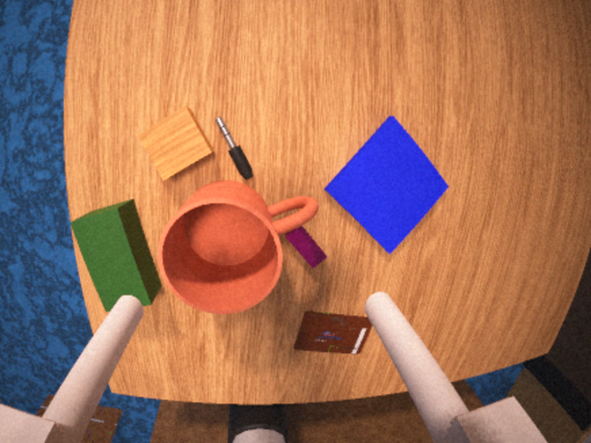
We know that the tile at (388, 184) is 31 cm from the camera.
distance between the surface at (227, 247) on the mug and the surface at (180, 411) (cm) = 60
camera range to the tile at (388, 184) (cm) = 31
